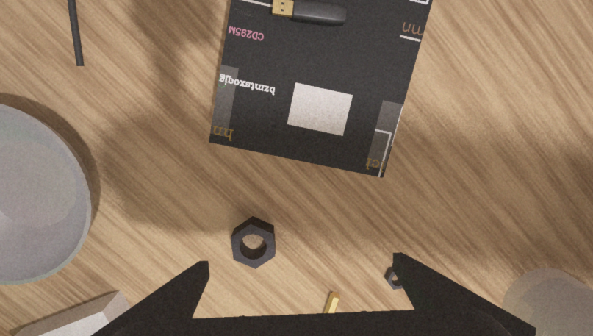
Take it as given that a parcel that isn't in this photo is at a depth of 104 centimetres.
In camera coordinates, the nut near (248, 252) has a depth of 25 centimetres.
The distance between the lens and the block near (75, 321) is 24 centimetres.
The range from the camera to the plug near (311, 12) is 18 centimetres.
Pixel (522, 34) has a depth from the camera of 23 centimetres.
